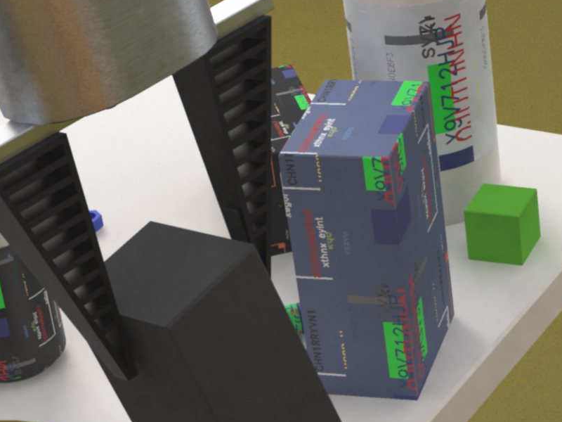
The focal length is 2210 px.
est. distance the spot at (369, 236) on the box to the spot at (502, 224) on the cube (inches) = 6.8
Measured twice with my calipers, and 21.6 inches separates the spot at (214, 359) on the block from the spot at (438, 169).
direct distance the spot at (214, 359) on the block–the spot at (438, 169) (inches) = 21.6
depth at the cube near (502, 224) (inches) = 50.7
